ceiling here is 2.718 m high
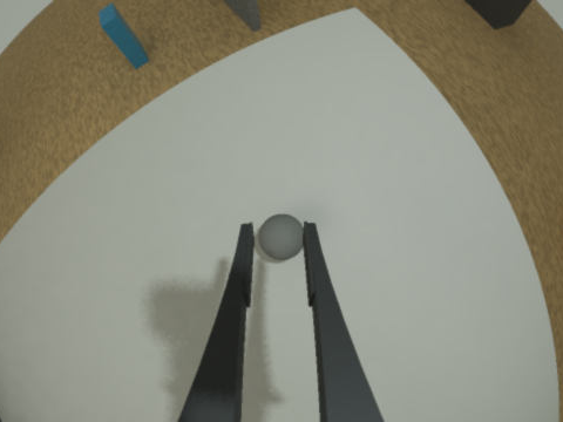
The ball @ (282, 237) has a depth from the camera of 0.203 m.
